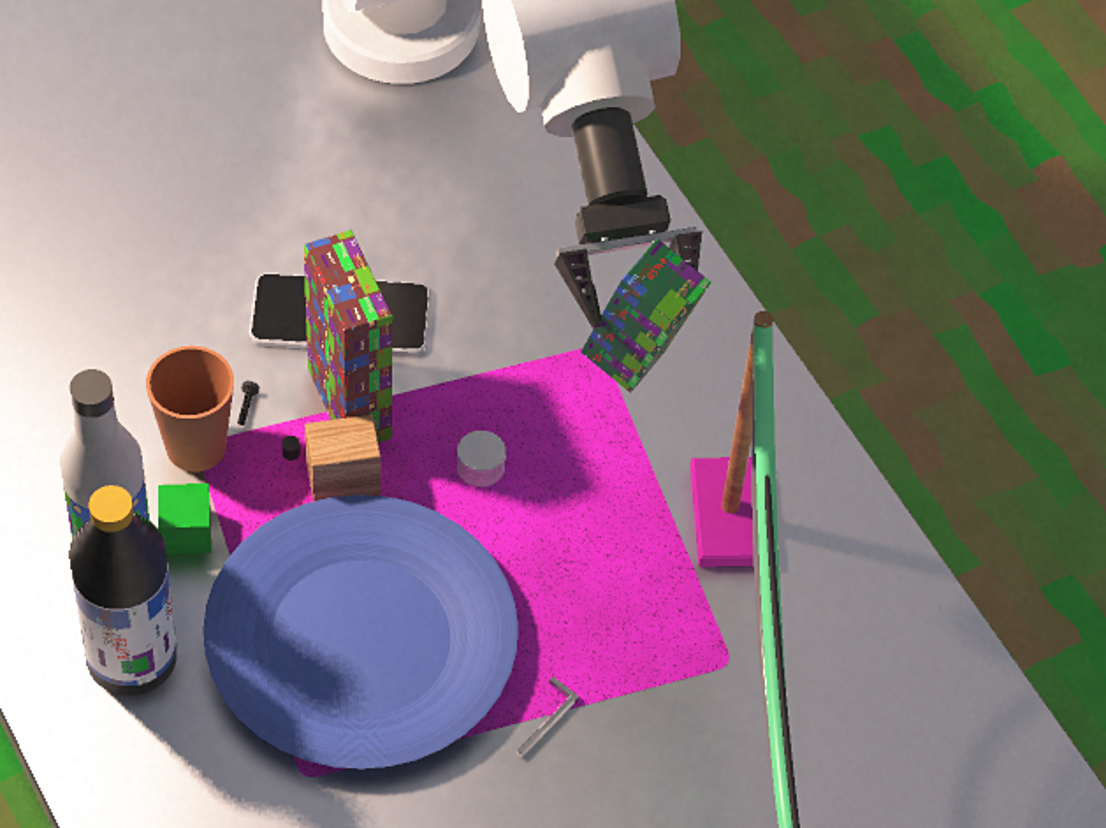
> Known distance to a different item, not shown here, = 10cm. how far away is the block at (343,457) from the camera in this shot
232cm
